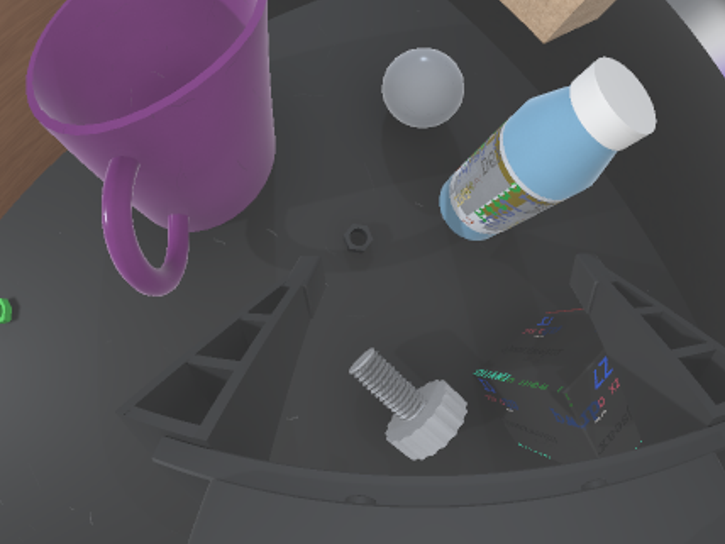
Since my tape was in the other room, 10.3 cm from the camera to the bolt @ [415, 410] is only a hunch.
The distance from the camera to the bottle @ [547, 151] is 10.5 cm.
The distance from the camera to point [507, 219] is 15.3 cm.
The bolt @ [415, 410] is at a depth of 14.9 cm.
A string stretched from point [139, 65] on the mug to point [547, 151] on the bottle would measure 19 cm.
